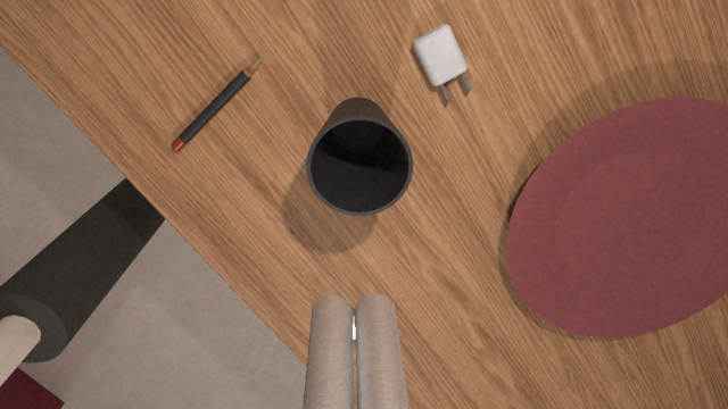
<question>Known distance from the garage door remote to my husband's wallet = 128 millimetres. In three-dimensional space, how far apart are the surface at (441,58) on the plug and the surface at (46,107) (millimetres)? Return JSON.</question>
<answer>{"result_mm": 1171}</answer>
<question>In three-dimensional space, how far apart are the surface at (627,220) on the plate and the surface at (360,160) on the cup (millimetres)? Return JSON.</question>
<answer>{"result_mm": 272}</answer>
